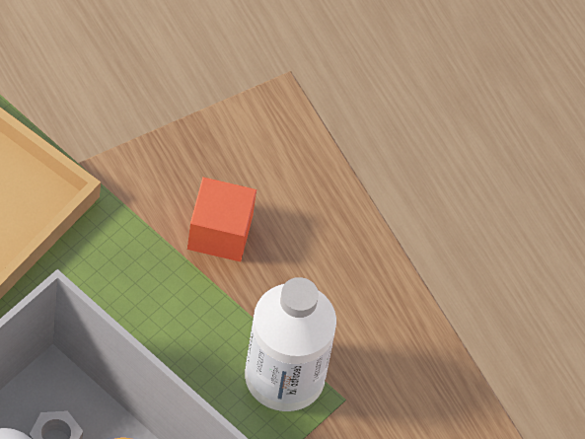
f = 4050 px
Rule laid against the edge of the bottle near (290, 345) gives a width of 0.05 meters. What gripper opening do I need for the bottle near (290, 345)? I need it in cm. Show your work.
Actual size ≈ 5.0 cm, as given
Answer: 5.0 cm
